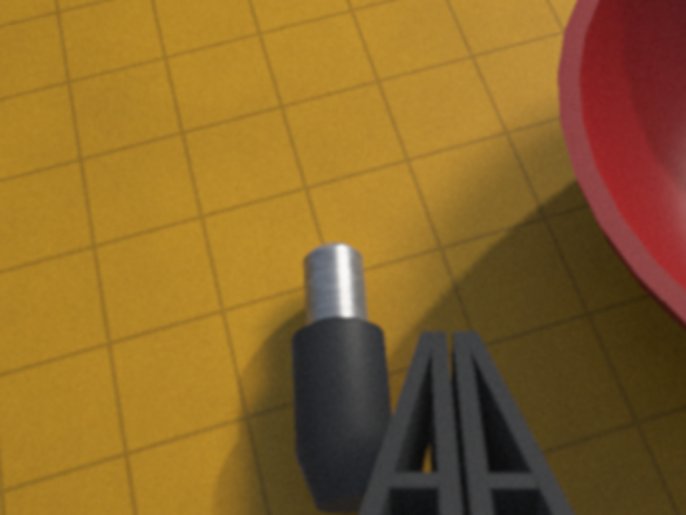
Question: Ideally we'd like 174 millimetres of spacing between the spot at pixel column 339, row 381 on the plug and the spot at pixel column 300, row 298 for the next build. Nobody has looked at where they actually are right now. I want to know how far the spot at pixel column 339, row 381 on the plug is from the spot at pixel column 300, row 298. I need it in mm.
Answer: 24 millimetres

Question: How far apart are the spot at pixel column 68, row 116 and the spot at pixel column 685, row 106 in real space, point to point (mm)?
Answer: 106 millimetres

